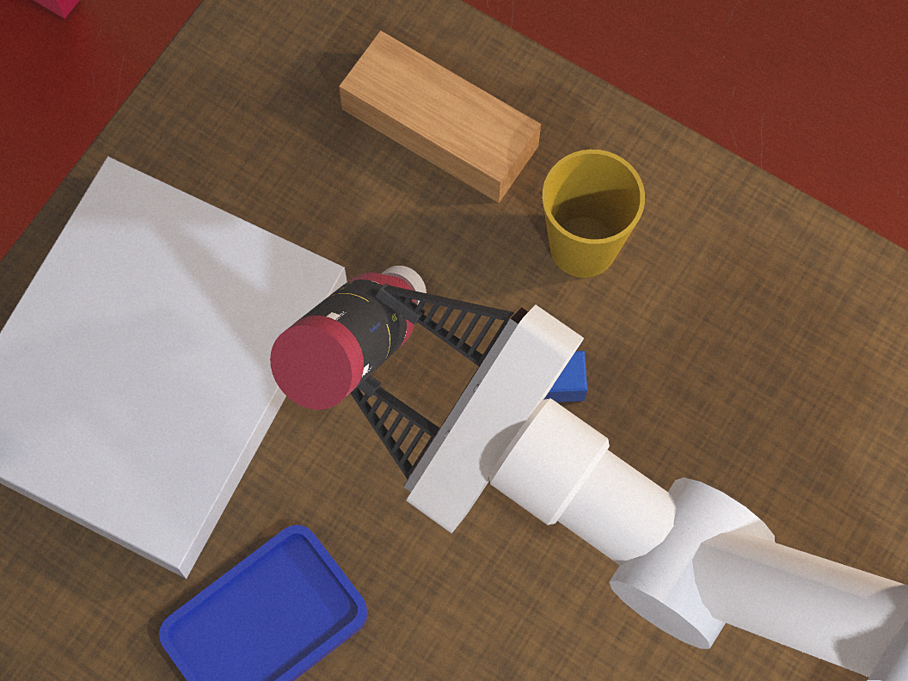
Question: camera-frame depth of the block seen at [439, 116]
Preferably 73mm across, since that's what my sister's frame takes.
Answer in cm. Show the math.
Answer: Real span ≈ 6.0 cm
Edge pixels: (416, 153), (461, 77)
Apparent span = √((461 - 416)² + (153 - 77)²) = 88 px
Focal length ≈ 1740 px
Distance = focal length × real span / apparent span = 1740 × 6.0 / 88 = 118.6 cm
